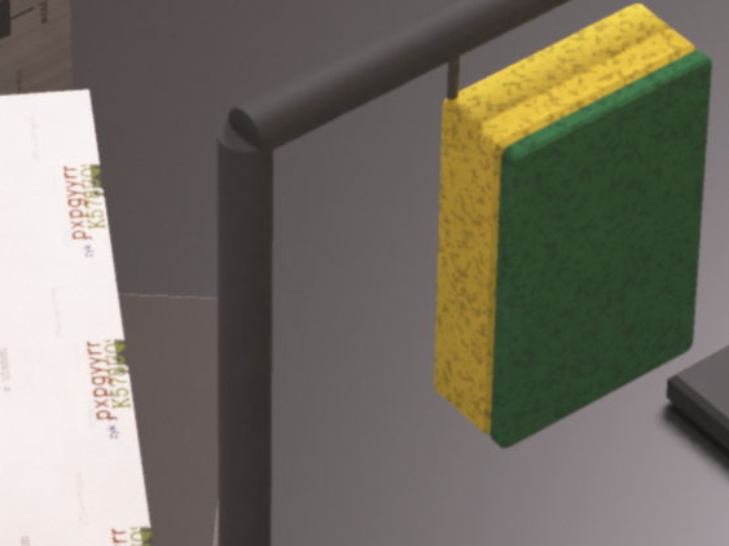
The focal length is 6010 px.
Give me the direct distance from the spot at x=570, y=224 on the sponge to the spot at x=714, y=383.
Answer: 0.28 m
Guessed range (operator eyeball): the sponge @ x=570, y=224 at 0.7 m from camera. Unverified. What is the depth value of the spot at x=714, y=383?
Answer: 1.89 m.
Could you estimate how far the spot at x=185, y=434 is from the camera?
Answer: Maybe 1.88 m.
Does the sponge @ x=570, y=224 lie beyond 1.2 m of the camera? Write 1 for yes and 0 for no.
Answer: 1
